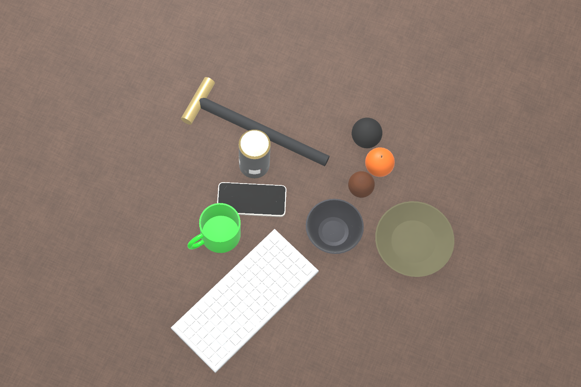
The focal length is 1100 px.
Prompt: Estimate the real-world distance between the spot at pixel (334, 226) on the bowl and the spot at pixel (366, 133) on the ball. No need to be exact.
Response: 21 cm

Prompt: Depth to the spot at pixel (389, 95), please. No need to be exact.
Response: 244 cm

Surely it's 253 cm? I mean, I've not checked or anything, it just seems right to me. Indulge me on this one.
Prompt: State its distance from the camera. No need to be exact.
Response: 244 cm

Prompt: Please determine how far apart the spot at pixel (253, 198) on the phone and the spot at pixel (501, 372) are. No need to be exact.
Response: 63 cm

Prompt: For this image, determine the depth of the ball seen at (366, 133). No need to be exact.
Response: 234 cm

